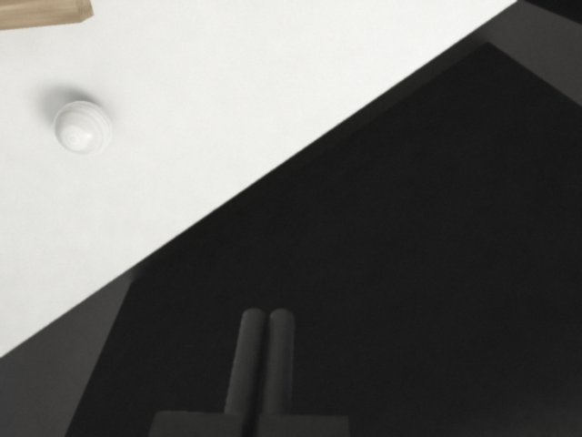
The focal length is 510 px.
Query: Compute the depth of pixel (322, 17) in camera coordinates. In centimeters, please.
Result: The camera is 35.2 centimeters from pixel (322, 17).
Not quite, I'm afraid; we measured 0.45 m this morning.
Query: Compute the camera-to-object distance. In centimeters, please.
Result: 45 centimeters from the camera.
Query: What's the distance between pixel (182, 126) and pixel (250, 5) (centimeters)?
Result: It comes to 13.2 centimeters.
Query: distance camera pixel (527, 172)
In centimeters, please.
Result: The camera is 85.8 centimeters from pixel (527, 172).
